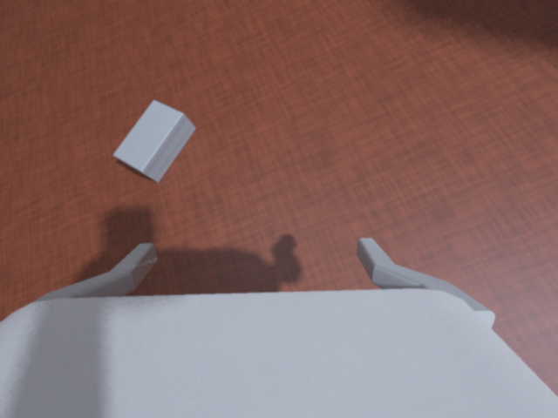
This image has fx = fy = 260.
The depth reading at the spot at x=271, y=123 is 25.1cm.
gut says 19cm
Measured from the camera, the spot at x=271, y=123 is 25.1cm away.
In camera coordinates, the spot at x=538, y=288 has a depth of 17.5cm.
